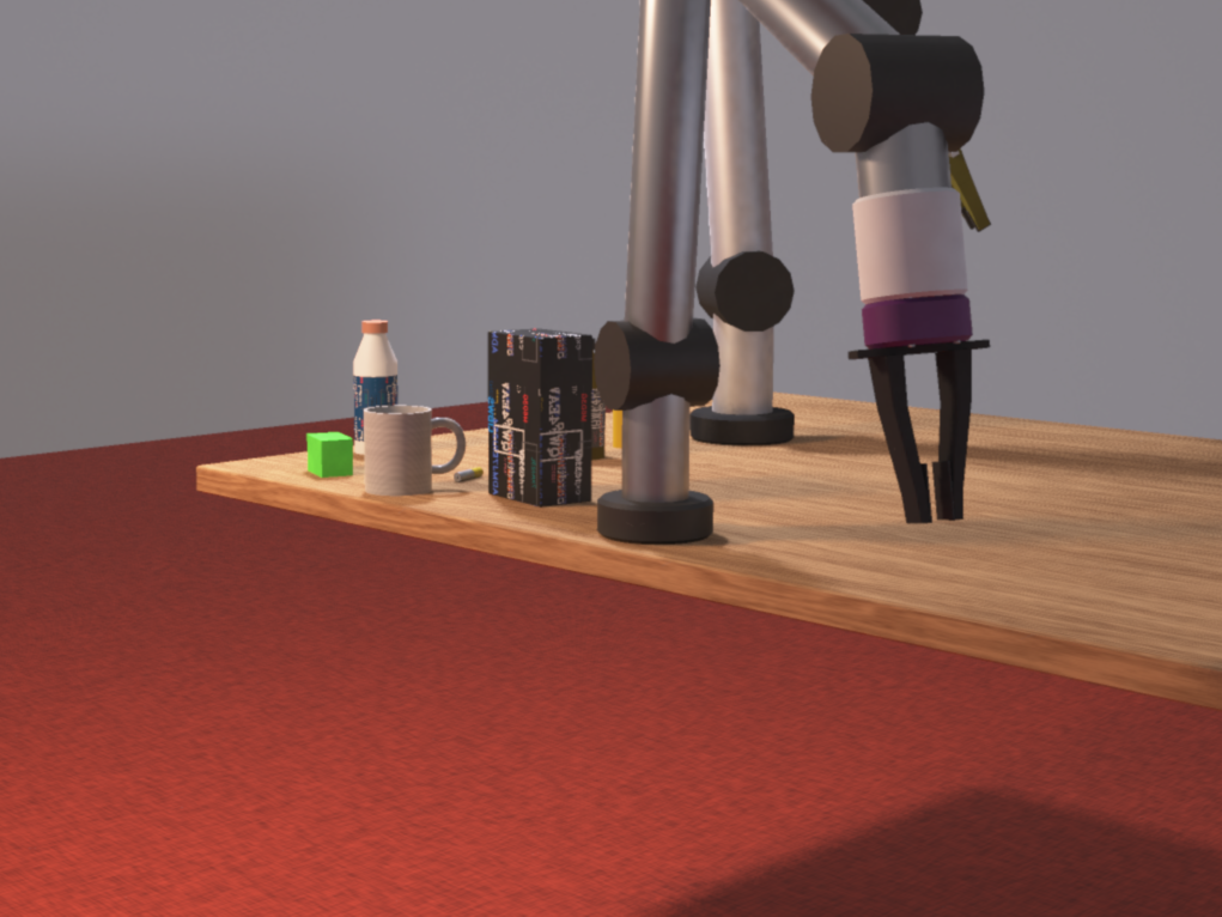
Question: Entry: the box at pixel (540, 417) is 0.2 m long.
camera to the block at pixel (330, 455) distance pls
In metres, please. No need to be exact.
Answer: 2.4

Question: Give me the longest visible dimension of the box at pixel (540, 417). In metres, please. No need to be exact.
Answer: 0.2

